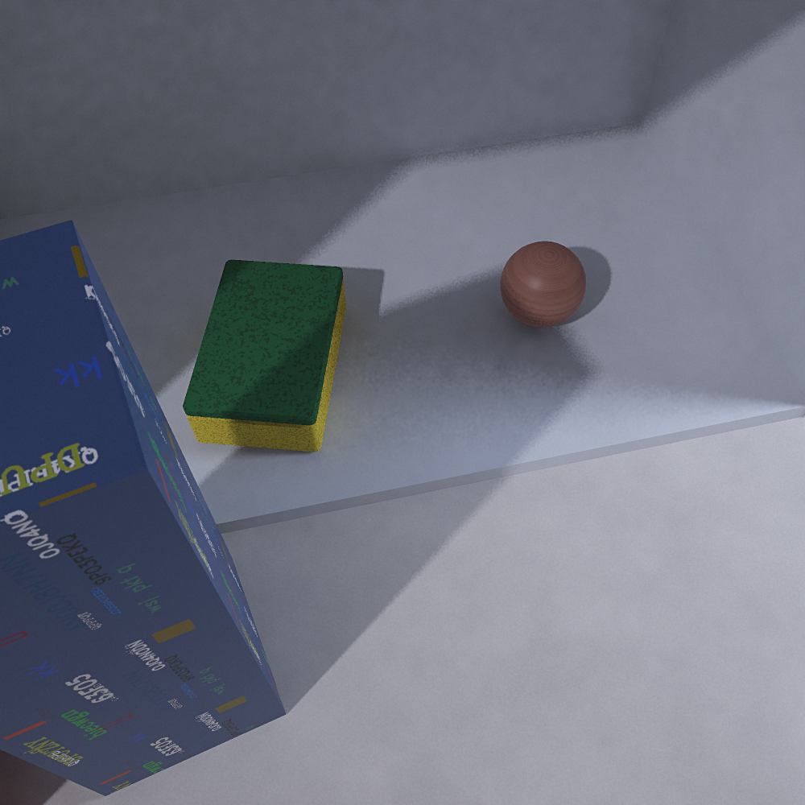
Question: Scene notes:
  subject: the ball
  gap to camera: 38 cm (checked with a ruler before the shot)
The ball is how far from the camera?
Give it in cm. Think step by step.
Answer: Distance = 38.0 cm (from the question)
So the depth is 38.0 cm.
